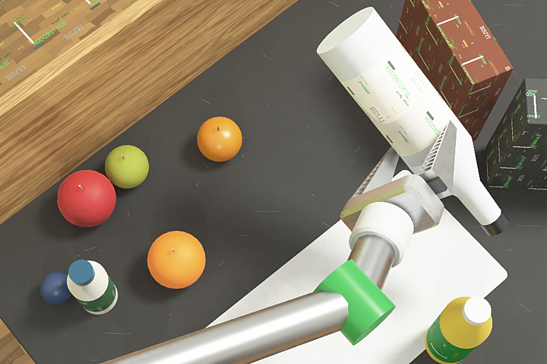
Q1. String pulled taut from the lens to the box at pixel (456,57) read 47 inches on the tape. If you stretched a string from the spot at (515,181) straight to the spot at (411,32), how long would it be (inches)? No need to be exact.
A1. Straight line: 12 inches.

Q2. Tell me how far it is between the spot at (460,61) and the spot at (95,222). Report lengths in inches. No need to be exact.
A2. It comes to 24 inches.

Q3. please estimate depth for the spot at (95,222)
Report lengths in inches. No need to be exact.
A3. That's 51 inches.

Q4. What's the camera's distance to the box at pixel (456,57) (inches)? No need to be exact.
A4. The depth is 47 inches.

